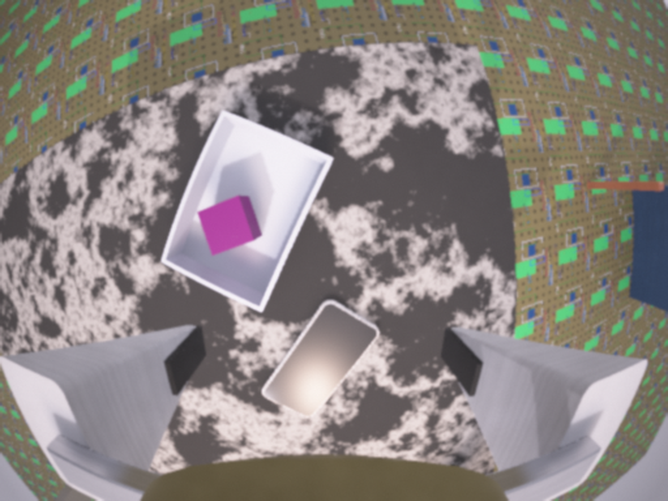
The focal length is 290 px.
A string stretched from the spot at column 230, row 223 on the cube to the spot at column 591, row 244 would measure 170.8 centimeters.
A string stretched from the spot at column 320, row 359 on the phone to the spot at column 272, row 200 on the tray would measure 18.4 centimeters.
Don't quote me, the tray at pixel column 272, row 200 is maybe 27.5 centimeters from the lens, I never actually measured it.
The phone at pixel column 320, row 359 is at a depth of 32 centimeters.
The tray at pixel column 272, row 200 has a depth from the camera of 29.4 centimeters.
